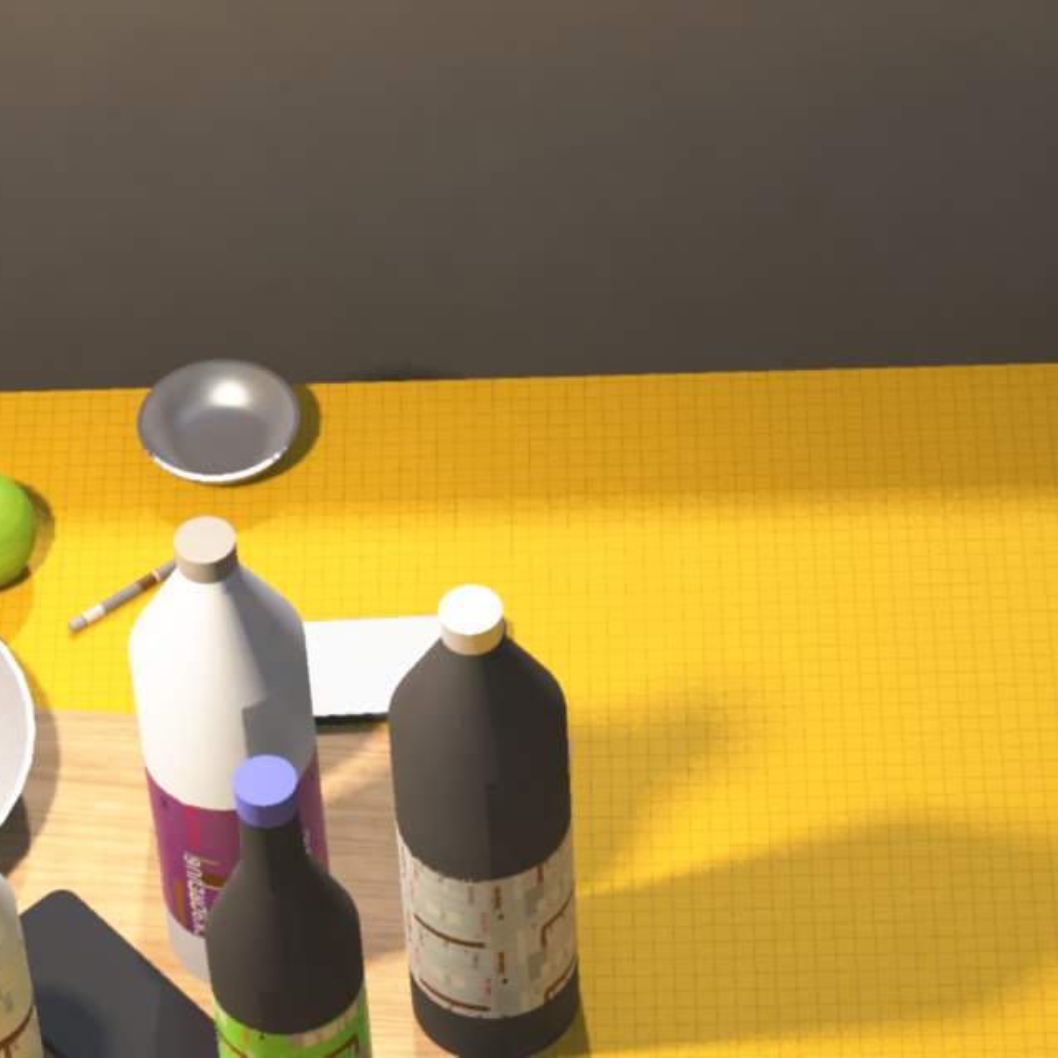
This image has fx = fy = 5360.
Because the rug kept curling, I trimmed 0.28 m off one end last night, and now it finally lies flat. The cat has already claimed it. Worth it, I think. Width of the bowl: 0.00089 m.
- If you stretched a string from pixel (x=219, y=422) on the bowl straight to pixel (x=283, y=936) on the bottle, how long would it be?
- 0.57 m.
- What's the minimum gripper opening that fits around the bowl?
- I think there's been a mix-up: it looks like 0.09 m, not 0.00089 m.
